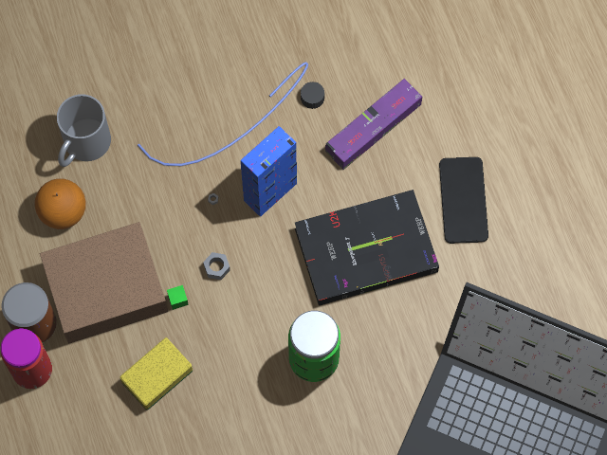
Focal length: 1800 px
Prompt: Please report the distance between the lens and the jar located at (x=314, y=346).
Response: 2.79 m

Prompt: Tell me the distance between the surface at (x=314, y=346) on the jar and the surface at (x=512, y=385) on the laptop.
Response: 0.35 m

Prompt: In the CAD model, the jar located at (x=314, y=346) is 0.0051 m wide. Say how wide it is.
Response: 0.0051 m can't be right. It looks like about 0.08 m.

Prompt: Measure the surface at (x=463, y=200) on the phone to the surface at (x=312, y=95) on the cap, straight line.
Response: 0.31 m

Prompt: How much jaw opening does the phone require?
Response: 0.07 m

